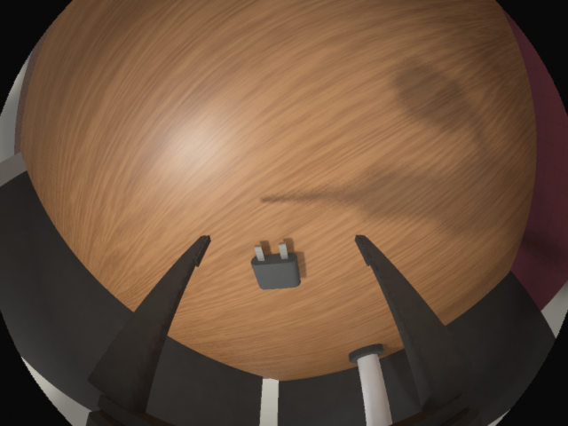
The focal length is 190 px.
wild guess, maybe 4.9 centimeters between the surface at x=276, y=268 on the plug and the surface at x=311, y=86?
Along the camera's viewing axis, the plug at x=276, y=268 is 16.7 centimeters out.
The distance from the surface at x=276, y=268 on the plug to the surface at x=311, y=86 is 15.4 centimeters.
